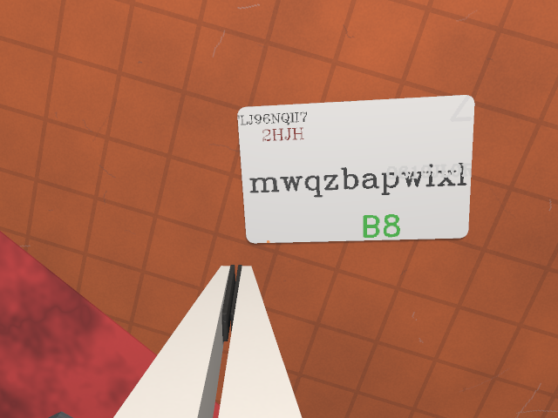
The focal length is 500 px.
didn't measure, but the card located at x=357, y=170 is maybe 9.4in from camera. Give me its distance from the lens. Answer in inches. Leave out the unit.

7.5

